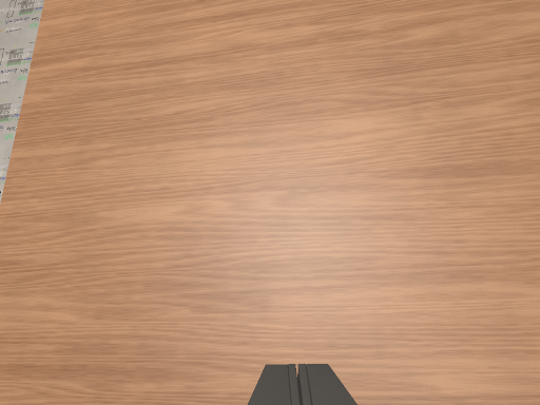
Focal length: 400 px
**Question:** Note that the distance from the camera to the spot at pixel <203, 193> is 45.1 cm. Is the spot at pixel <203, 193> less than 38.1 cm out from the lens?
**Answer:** No.

